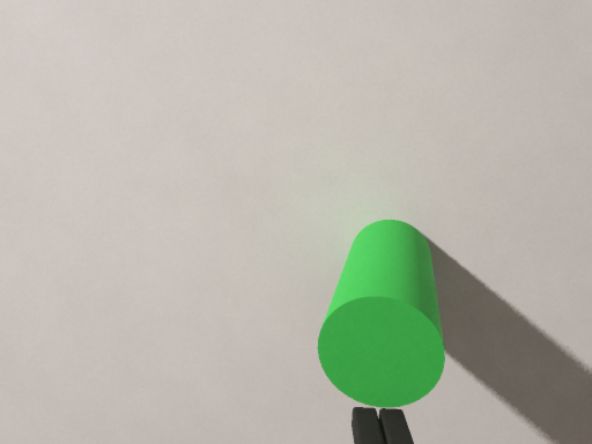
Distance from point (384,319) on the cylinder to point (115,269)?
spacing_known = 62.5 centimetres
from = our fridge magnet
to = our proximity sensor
17.2 centimetres
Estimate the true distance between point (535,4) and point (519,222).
8.5 centimetres
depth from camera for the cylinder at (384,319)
12.7 centimetres
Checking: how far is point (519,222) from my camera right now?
18.9 centimetres
